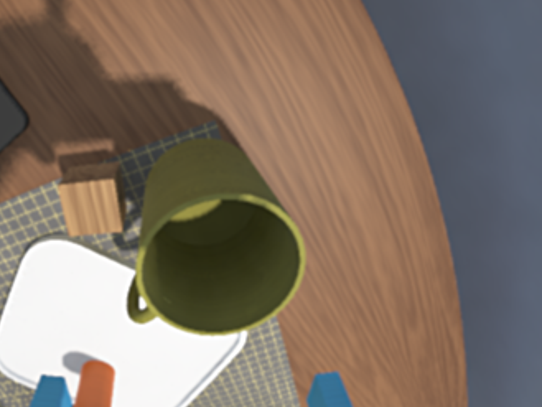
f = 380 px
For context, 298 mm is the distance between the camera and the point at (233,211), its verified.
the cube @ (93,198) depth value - 228 mm
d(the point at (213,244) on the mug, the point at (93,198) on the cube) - 109 mm
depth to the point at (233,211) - 298 mm
